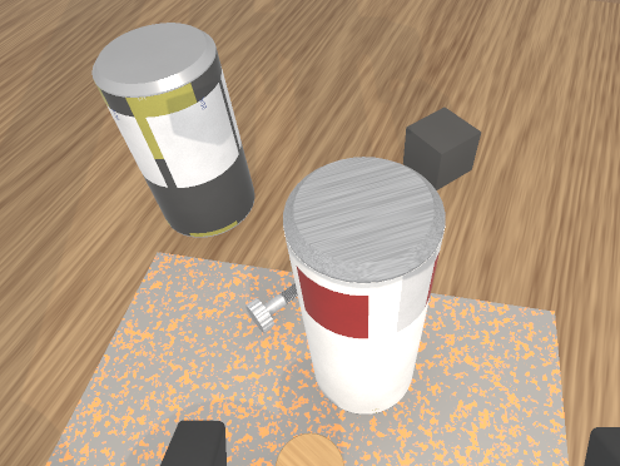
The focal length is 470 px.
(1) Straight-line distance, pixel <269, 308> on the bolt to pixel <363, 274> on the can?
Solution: 14 centimeters
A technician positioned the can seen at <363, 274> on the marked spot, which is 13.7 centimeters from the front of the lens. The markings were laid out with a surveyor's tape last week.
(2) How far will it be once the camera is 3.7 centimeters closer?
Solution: 10 centimeters
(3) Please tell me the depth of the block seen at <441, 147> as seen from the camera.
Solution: 30.6 centimeters
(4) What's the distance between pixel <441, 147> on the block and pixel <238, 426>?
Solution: 20.9 centimeters
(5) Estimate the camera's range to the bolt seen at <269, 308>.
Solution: 26.8 centimeters
